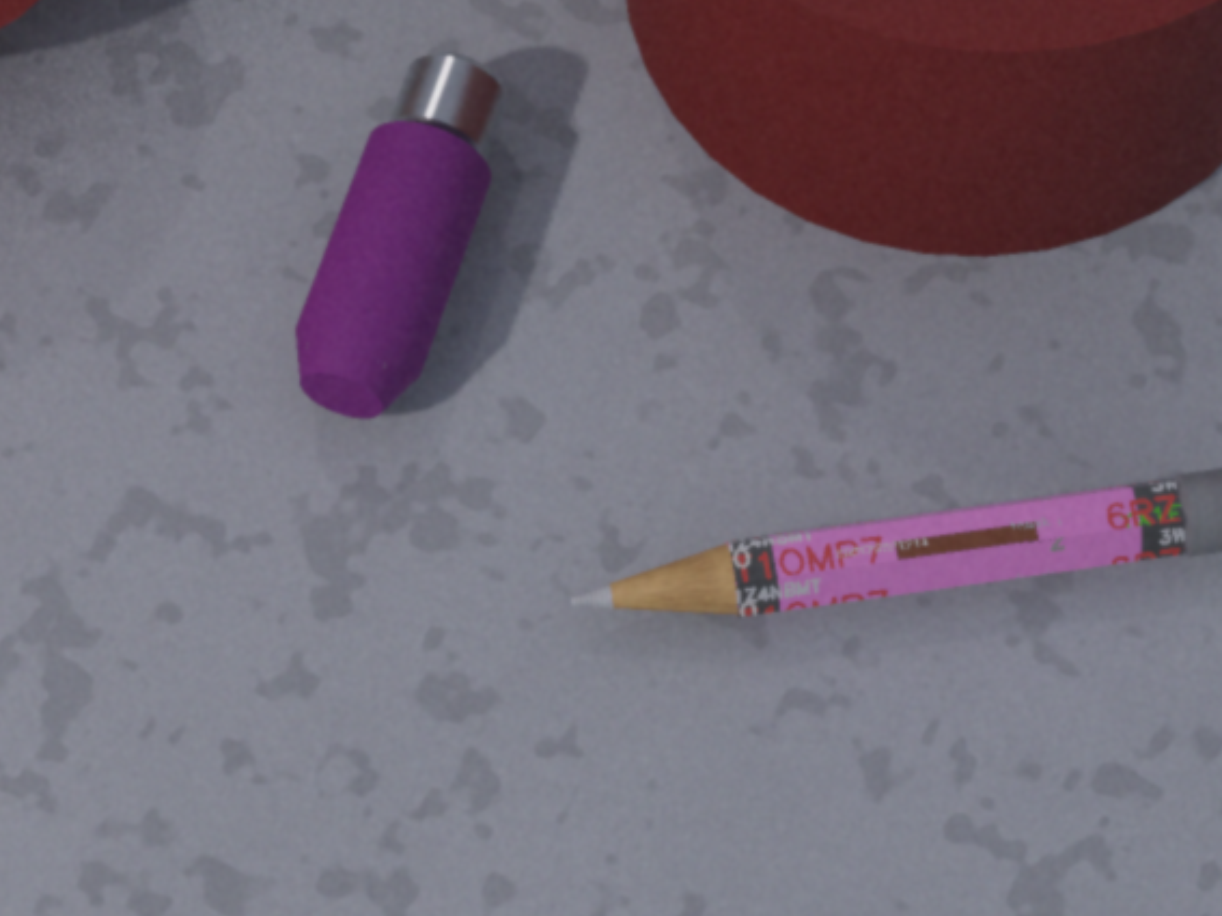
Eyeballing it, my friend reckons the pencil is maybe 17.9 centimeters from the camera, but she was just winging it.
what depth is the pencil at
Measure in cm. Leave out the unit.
37.4
